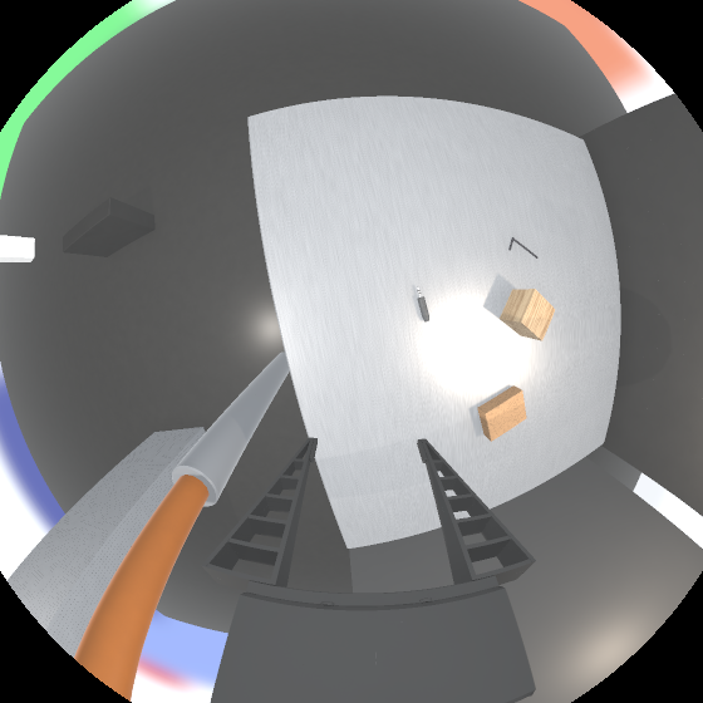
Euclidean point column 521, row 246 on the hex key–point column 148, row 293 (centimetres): 160
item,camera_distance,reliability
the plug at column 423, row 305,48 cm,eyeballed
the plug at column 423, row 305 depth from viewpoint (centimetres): 31
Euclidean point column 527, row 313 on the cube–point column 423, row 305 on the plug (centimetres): 14
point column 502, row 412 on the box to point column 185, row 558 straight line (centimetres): 286
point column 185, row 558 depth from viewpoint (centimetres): 152
